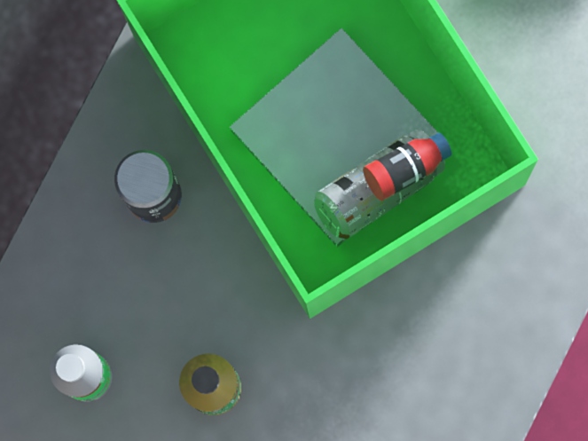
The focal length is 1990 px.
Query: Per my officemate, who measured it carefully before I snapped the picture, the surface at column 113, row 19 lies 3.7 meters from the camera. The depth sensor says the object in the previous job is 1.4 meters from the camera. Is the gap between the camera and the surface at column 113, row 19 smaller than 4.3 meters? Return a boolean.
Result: true
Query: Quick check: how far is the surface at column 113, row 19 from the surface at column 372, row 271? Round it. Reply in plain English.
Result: I get 1 meter.
